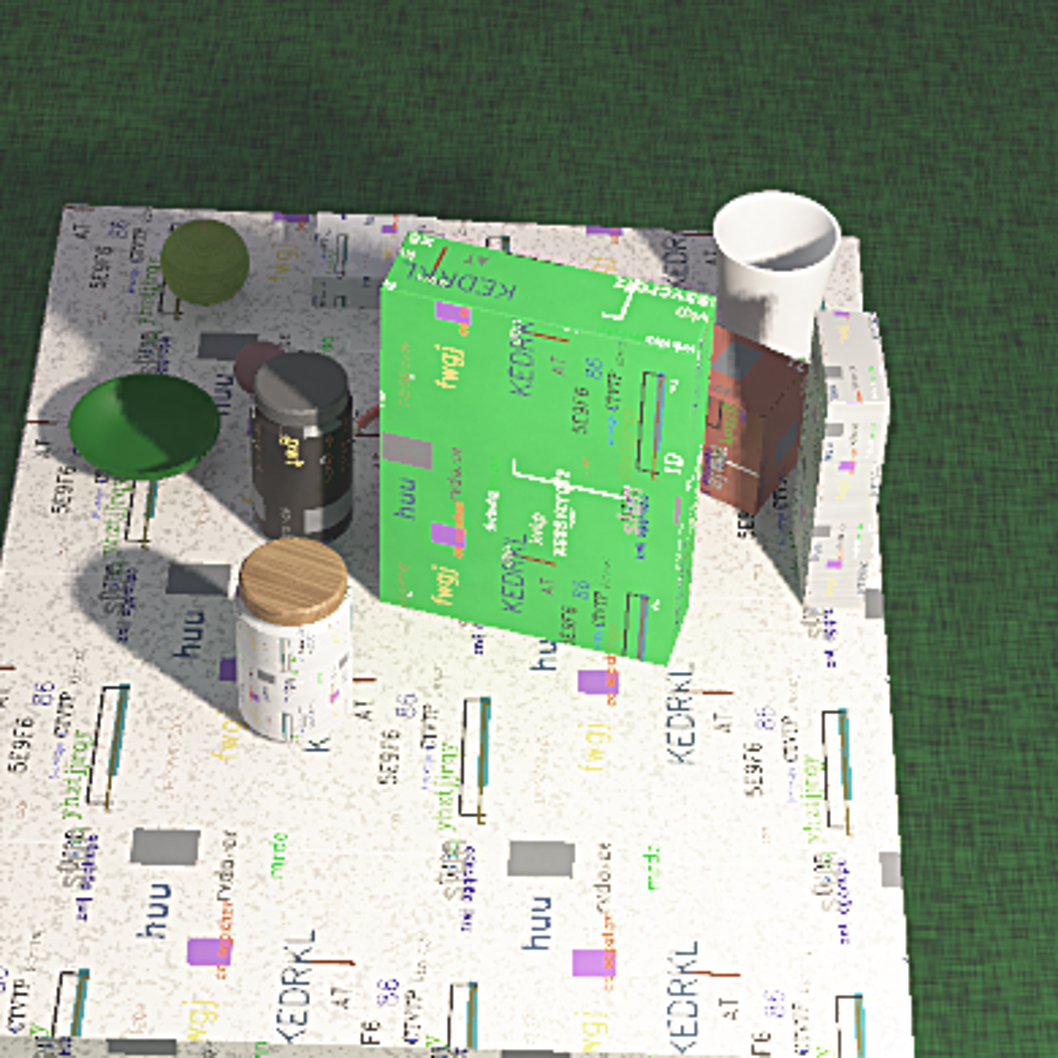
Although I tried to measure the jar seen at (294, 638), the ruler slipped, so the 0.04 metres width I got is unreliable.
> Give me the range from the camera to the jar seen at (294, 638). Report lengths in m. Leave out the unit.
2.22
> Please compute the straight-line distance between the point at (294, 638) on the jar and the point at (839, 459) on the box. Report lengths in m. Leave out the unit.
0.37
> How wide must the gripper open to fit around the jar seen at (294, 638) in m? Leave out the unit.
0.07
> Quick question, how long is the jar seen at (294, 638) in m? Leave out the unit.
0.13
